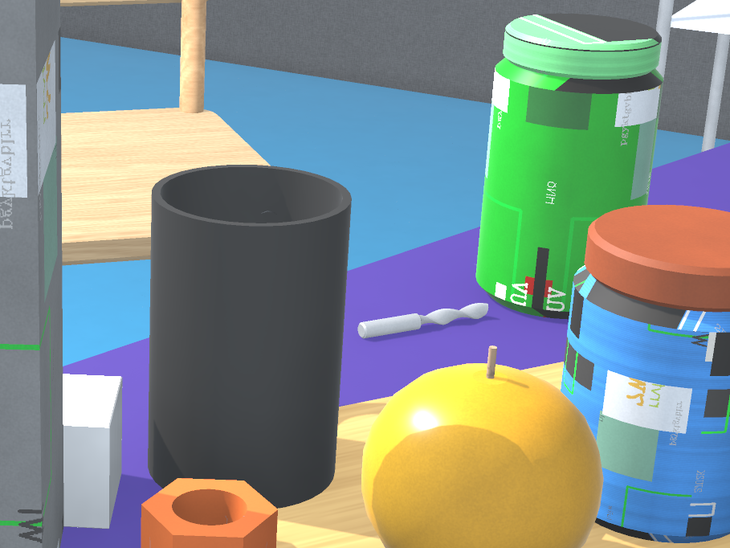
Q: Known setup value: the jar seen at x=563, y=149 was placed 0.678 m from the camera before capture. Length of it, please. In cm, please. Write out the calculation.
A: Distance ≈ 67.8 cm, as given
Endpoints: (552, 318), (585, 14)
Apparent size = √((585 − 552)² + (318 − 14)²) = 306 px
Focal length ≈ 1670 px
True size = distance × apparent size ÷ focal length = 67.8 × 306 ÷ 1670 = 12.4 cm
